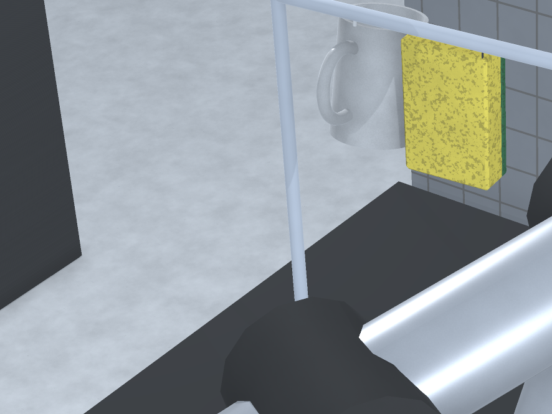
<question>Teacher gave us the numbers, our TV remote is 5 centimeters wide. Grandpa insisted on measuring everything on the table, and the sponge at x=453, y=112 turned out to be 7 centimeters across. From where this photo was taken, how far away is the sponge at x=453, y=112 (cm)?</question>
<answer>The camera is 136 centimeters from the sponge at x=453, y=112.</answer>
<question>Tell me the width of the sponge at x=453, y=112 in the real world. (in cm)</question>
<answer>The stated value is 7 centimeters.</answer>
